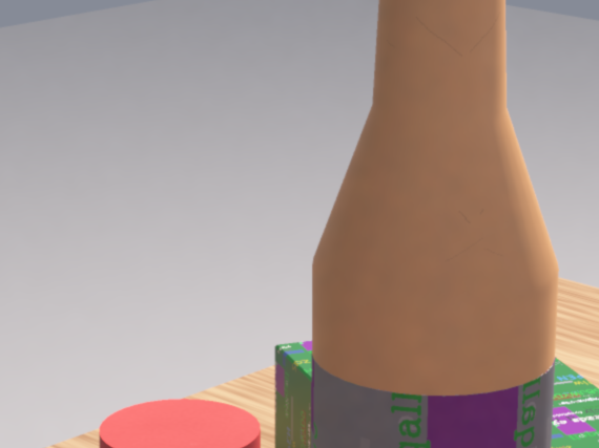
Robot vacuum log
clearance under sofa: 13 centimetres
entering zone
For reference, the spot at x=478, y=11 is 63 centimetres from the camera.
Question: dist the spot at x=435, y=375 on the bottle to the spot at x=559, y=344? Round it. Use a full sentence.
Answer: The spot at x=435, y=375 on the bottle and the spot at x=559, y=344 are 49 centimetres apart.

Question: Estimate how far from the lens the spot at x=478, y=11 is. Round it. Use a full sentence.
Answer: Seen from the camera, the spot at x=478, y=11 lies at a depth of 63 centimetres.

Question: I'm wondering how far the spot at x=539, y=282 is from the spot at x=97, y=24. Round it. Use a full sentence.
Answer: The straight-line distance between the spot at x=97, y=24 and the spot at x=539, y=282 is 719 centimetres.

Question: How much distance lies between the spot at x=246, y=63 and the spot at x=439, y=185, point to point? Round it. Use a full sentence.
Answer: The spot at x=246, y=63 and the spot at x=439, y=185 are 653 centimetres apart.

